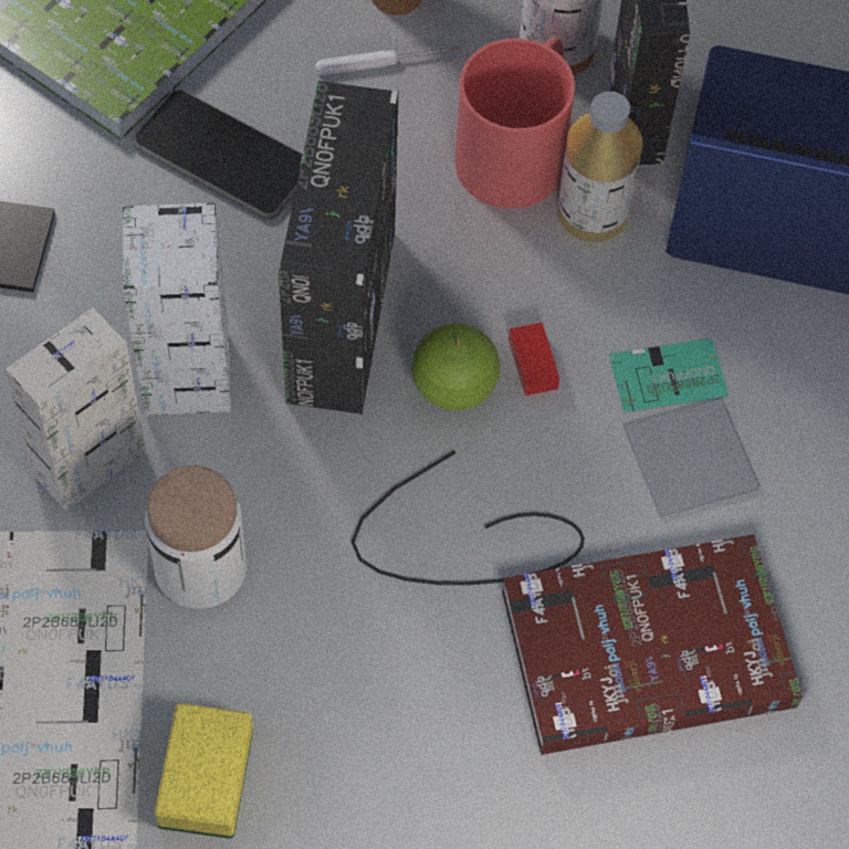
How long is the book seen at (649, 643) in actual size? 0.2 metres
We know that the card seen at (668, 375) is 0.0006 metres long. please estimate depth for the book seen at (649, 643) 1.66 metres
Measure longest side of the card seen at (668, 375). It looks closer to 0.09 metres, so I'd double-check that 0.0006 metres.
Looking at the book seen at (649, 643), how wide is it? 0.14 metres
